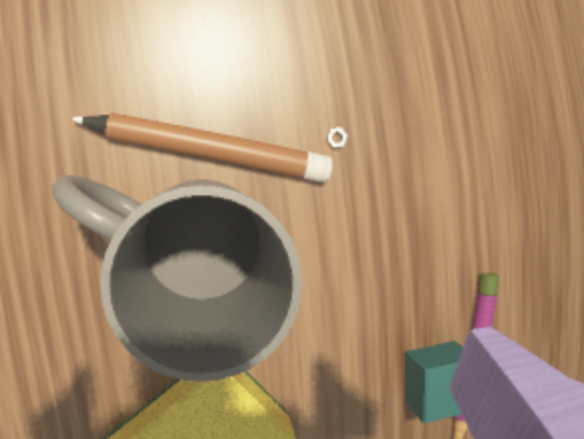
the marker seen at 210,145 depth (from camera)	25.9 centimeters
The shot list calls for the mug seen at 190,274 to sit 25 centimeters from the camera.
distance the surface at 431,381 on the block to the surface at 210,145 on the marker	17.3 centimeters
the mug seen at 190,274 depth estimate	27.3 centimeters
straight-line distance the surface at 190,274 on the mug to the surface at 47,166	9.8 centimeters
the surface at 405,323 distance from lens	30.2 centimeters
